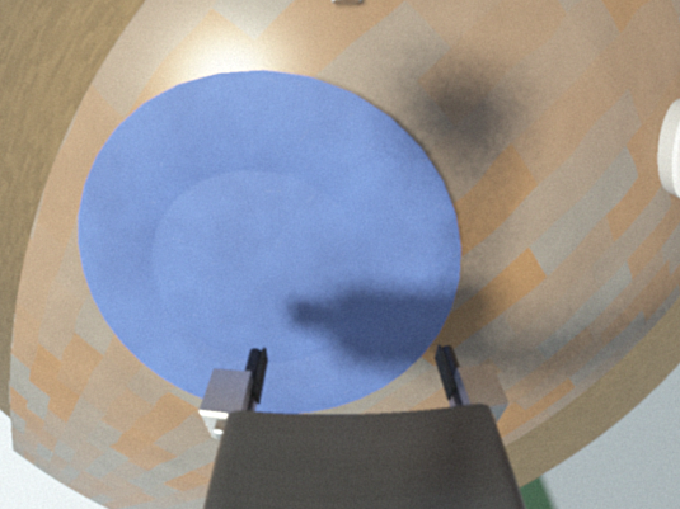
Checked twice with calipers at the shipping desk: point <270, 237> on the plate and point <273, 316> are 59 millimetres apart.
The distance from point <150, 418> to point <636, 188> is 517 millimetres.
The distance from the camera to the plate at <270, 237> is 188 millimetres.
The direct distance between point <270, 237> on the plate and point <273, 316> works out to 59 millimetres.
